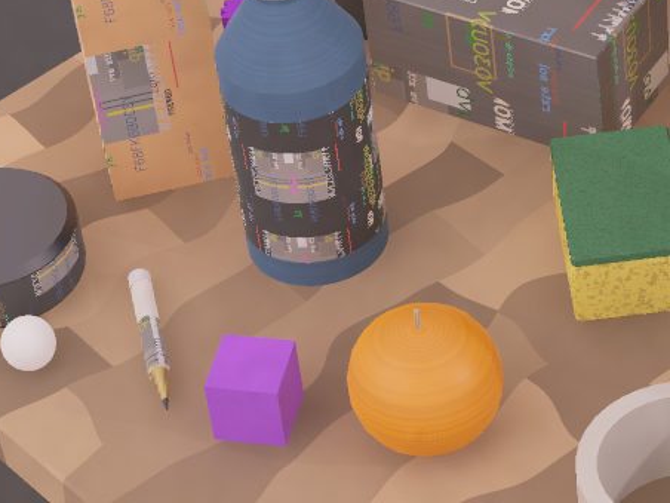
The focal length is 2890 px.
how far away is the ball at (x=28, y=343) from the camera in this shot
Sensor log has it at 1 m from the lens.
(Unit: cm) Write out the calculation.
Depth ≈ 100.0 cm (from the question)
So the depth is 100.0 cm.
